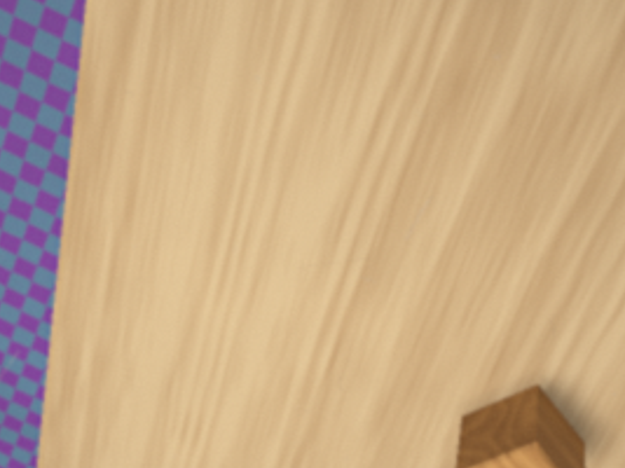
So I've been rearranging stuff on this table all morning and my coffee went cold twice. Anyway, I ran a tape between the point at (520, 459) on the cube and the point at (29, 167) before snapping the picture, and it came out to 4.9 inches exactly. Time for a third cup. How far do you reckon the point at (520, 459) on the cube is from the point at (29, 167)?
4.9 inches.
